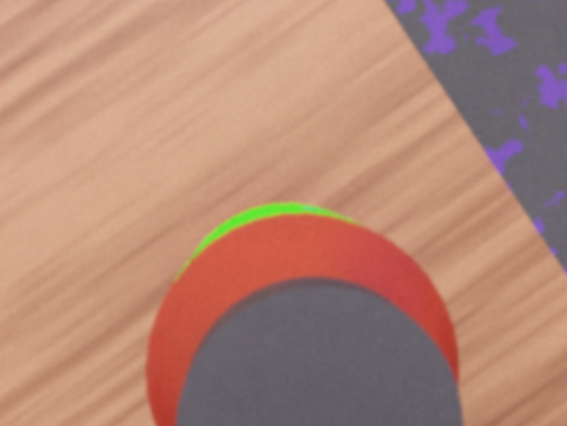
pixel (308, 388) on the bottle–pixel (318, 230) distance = 35mm
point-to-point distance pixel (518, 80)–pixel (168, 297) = 114mm
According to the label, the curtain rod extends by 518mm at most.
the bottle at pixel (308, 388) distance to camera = 120mm
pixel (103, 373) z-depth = 241mm
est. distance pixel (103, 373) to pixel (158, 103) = 56mm
